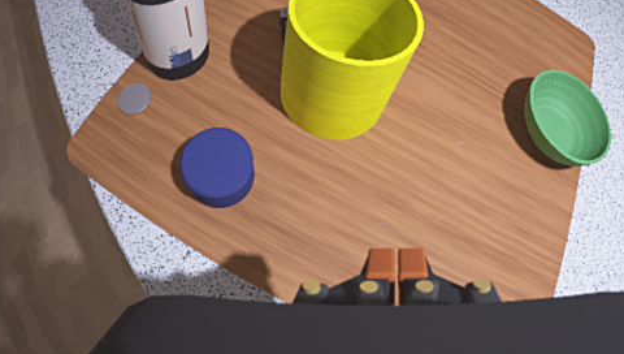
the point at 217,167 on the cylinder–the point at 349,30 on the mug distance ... 129 mm
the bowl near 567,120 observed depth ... 291 mm
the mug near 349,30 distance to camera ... 264 mm
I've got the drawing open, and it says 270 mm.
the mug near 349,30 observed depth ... 270 mm
